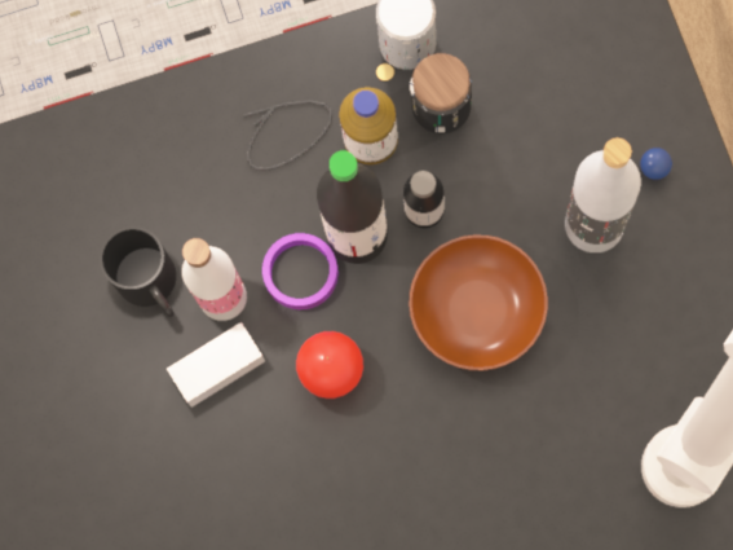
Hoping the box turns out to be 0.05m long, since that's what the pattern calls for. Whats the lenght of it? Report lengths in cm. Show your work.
Distance ≈ 207.6 cm
Opposite edges: (178, 388), (252, 342)
Size in the image = √((252 − 178)² + (388 − 342)²) = 87 px
Focal length ≈ 1690 px
Real size = distance × size in the image ÷ focal length = 207.6 × 87 ÷ 1690 = 10.7 cm
